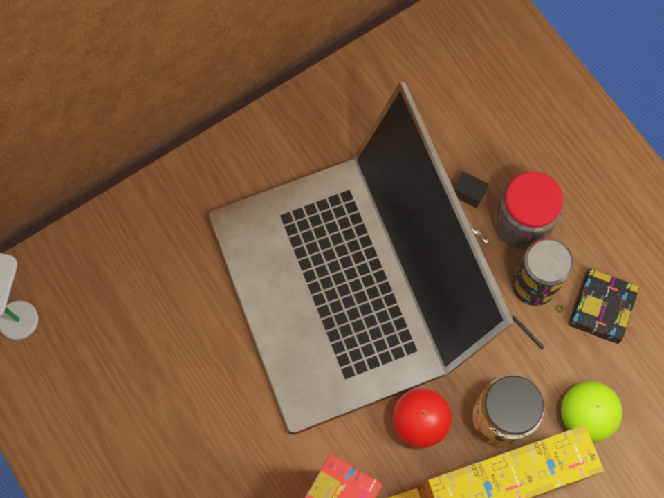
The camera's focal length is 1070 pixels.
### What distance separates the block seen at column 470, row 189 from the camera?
about 1.6 metres

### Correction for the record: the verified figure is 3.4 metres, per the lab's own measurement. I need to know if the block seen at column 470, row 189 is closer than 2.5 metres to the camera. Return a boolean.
false

